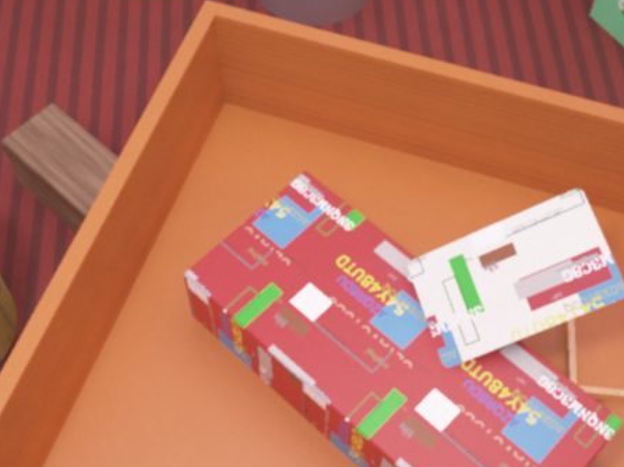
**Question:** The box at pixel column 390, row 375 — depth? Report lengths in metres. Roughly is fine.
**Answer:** 0.43 m

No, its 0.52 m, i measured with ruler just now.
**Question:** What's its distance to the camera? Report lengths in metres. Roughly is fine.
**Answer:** 0.52 m

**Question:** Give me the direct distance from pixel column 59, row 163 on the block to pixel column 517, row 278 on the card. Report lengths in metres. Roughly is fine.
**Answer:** 0.29 m

